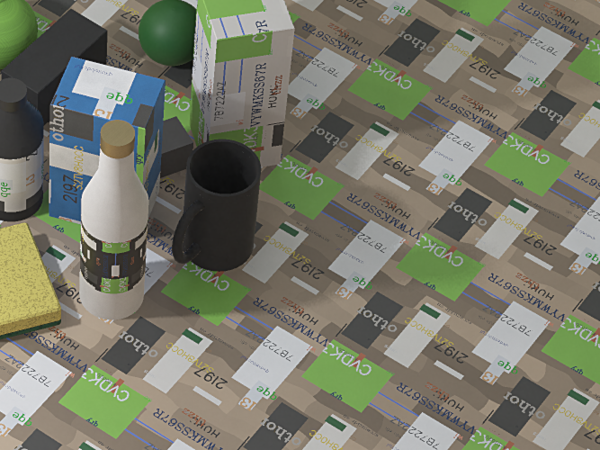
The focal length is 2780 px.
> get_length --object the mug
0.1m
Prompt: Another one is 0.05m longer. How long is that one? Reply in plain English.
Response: Going by the figure you gave, it's 0.15m.

